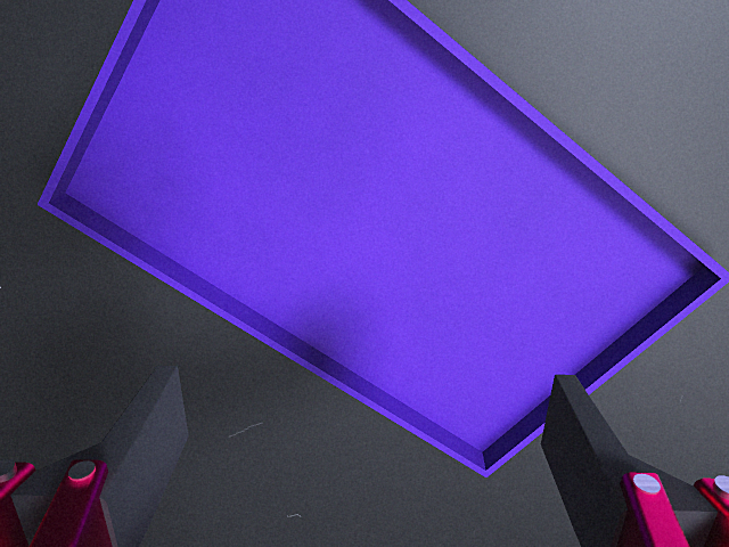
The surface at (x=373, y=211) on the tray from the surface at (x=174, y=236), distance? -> ~9.3 centimetres
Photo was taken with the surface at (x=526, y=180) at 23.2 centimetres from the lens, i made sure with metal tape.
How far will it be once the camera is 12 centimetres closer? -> That comes to 11.2 centimetres.
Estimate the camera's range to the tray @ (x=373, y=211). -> Depth: 24.2 centimetres.
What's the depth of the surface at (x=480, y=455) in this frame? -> The camera is 30.1 centimetres from the surface at (x=480, y=455).
